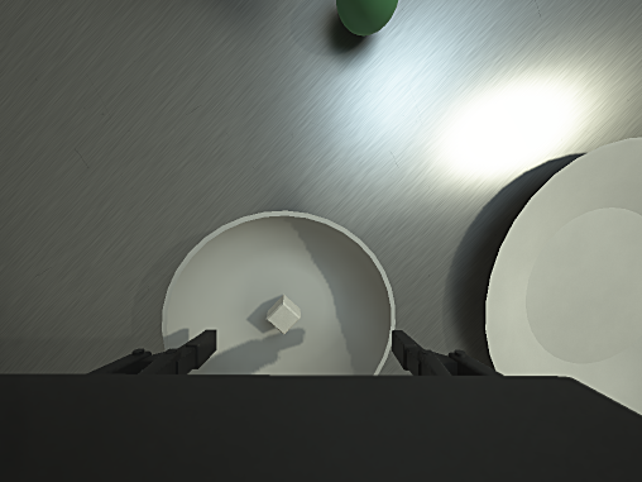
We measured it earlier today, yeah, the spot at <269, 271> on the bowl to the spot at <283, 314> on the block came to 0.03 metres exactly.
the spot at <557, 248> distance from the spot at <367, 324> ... 0.159 metres
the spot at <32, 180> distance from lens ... 0.148 metres
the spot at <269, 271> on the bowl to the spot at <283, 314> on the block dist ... 0.03 metres
